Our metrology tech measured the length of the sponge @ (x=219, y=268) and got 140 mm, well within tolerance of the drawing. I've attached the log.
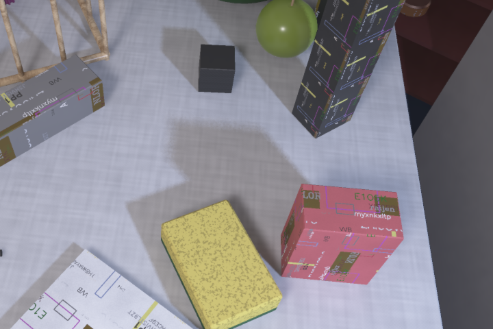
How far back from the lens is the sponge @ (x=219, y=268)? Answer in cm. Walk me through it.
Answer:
Physical span = 14.0 cm (your figure)
Endpoints: (194, 211), (247, 321)
Span in pixels = sqrt((247 - 194)^2 + (321 - 211)^2) = 122 px
Focal length: about 570 px
Depth = focal length * physical span / span in pixels = 570 * 14.0 / 122 = 65.4 cm
